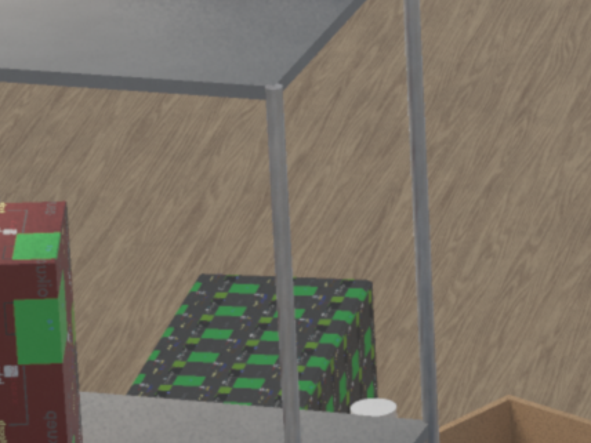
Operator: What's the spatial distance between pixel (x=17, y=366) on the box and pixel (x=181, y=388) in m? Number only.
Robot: 2.12
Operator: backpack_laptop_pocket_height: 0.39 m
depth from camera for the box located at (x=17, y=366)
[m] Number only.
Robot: 3.79
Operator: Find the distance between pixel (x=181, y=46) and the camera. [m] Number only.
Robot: 3.69
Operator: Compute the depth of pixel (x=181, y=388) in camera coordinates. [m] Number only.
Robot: 5.9
